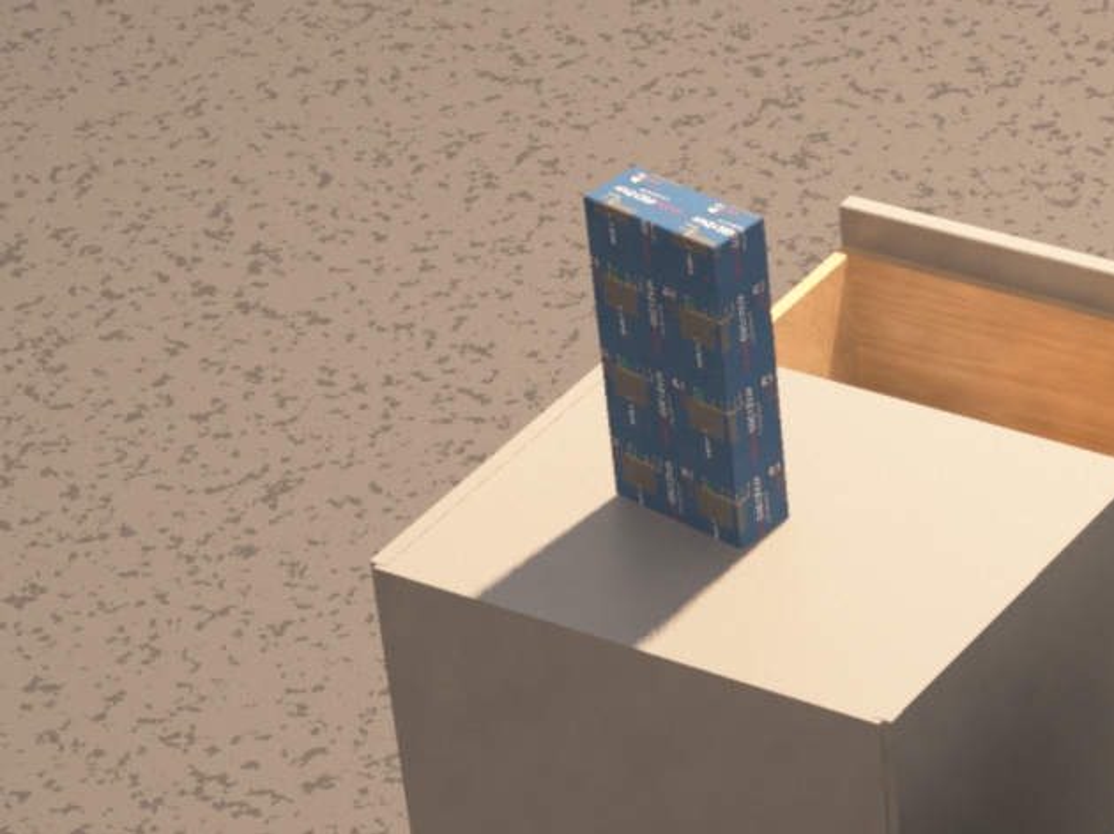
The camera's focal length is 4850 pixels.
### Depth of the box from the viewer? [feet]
Approx. 7.7 ft

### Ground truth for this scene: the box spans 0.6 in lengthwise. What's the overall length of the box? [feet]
0.6 in can't be right. It looks like about 0.6 ft.

